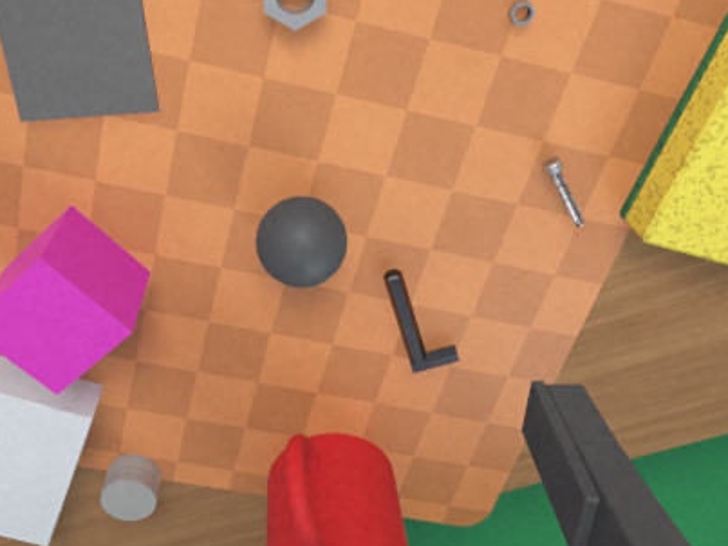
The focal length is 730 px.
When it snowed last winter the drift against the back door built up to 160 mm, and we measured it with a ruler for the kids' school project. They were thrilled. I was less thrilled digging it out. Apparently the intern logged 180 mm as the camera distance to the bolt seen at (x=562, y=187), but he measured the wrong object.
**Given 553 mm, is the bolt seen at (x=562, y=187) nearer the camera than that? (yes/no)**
yes

